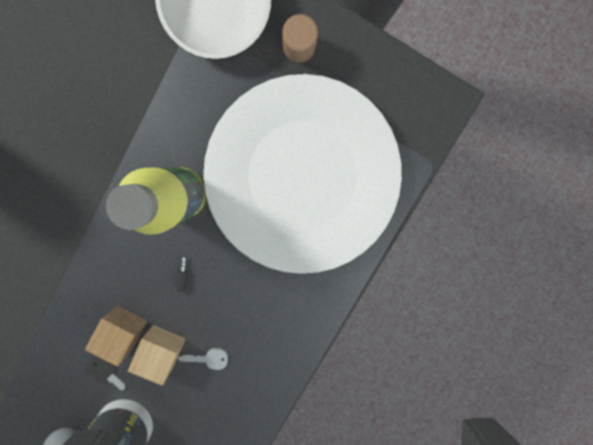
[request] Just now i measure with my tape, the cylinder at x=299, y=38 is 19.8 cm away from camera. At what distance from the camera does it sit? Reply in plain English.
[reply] 19.8 cm from the camera.
